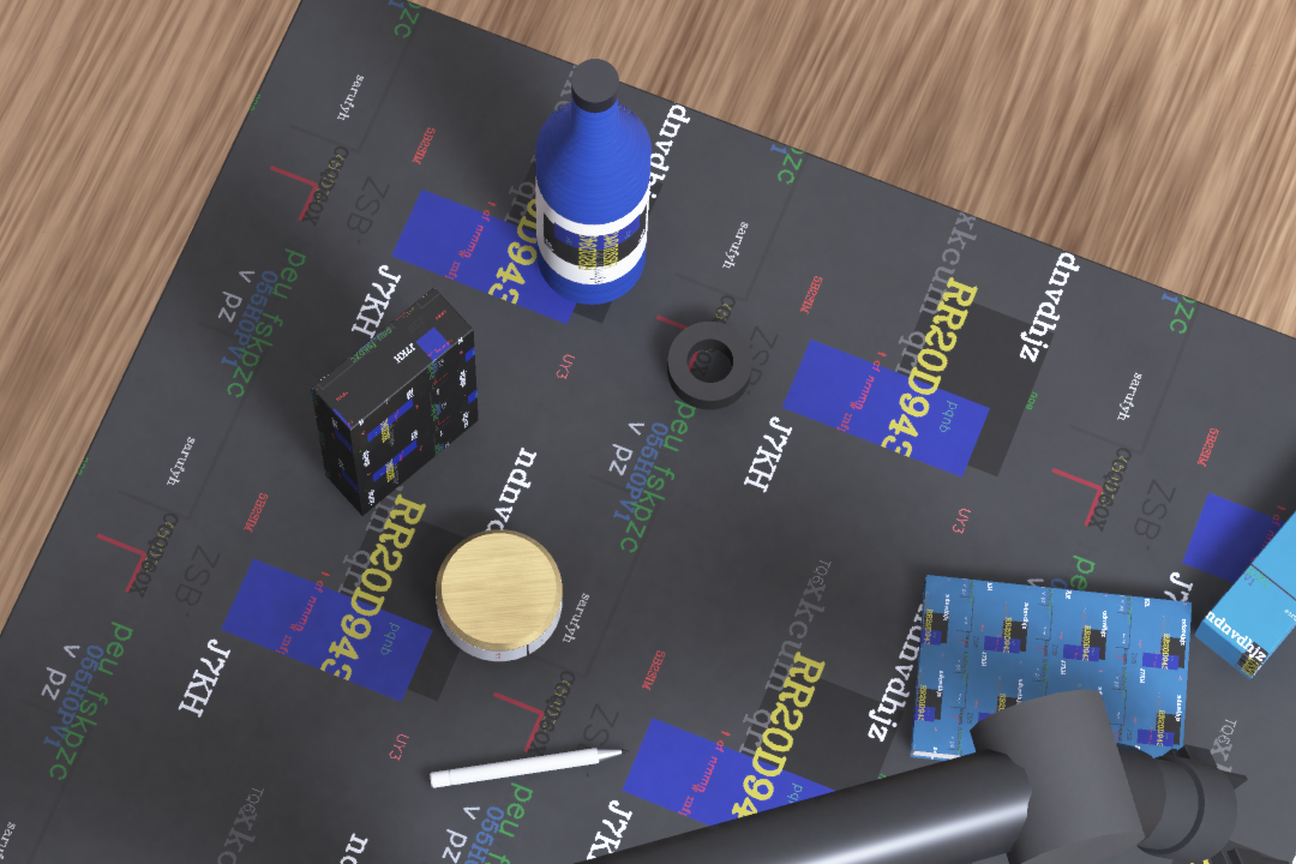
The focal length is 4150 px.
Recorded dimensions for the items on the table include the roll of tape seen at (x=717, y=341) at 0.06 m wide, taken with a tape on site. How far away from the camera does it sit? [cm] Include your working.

Actual span ≈ 6.0 cm (your figure)
Endpoints: (667, 366), (751, 366)
Span in pixels = 751 − 667 = 84 px
Distance = focal length × actual span ÷ span in pixels = 4150 × 6.0 ÷ 84 = 296.4 cm
